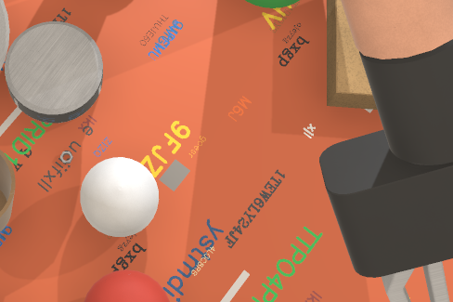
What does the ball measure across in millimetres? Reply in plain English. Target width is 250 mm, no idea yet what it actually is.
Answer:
63 mm, roughly.
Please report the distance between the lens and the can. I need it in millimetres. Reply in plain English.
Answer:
Somewhere near 888 mm.
